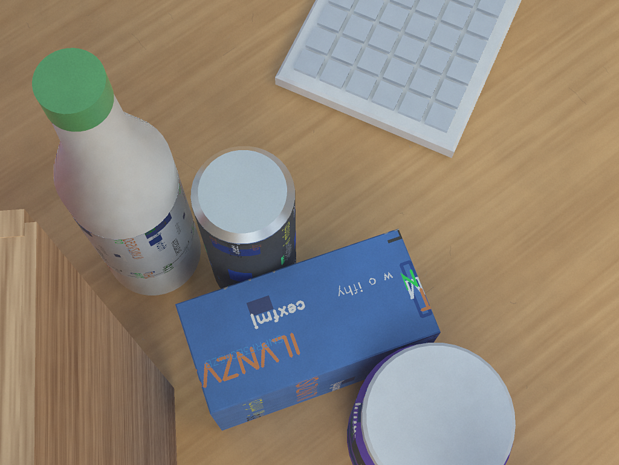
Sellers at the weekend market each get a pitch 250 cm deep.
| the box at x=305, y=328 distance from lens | 49.8 cm |
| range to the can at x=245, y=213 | 46 cm |
